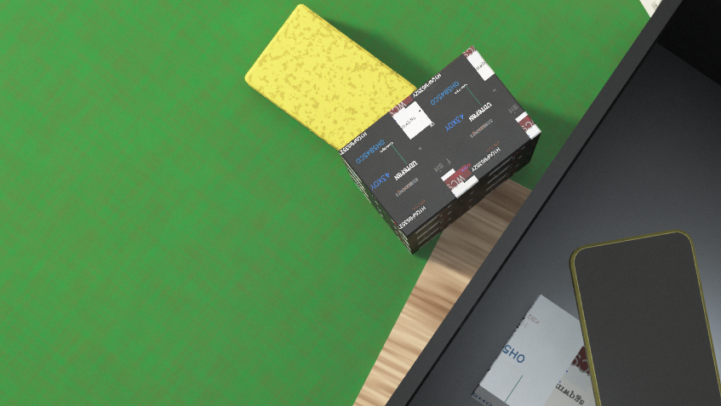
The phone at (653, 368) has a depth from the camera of 1.28 meters.
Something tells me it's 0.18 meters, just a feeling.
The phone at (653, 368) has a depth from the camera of 1.28 meters.
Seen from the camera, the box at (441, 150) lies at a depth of 1.21 meters.
